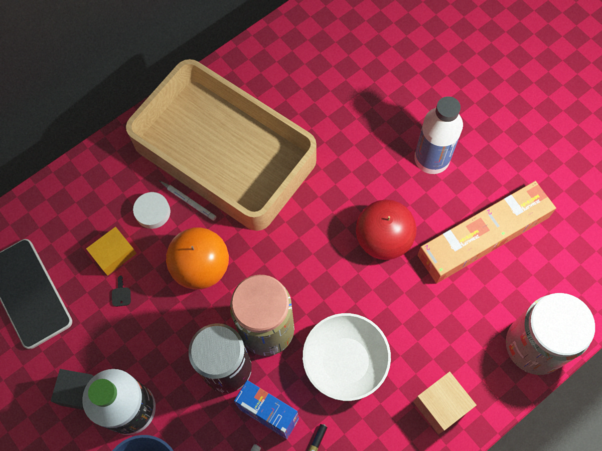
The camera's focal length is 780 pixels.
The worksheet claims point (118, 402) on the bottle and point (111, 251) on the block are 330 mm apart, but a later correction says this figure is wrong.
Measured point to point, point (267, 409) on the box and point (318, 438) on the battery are 102 mm apart.
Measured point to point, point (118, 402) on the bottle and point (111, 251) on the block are 243 mm apart.
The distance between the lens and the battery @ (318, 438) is 993 mm.
